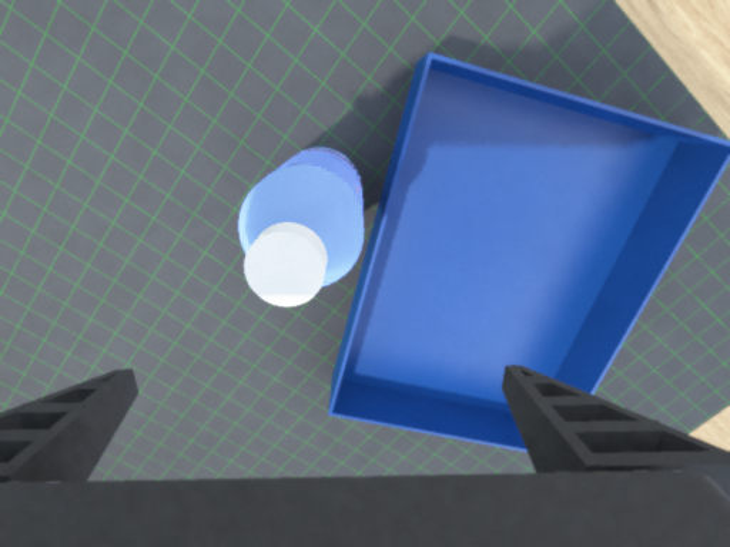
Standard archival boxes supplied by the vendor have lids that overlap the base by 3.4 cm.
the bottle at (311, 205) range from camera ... 17 cm
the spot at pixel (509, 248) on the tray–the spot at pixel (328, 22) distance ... 21 cm
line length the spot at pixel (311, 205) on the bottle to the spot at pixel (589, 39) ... 23 cm
